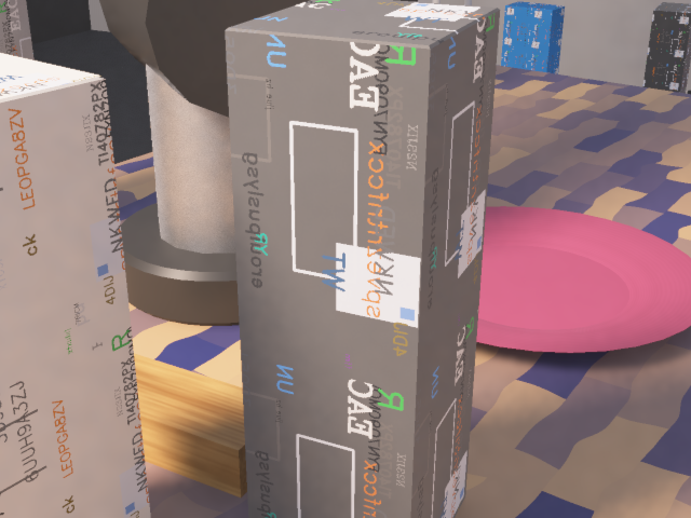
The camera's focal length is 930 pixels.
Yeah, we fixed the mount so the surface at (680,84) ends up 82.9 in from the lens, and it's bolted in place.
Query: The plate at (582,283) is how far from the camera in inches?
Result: 29.2 in
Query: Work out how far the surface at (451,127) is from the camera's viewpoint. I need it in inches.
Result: 14.4 in
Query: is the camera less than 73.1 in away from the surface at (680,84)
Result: no
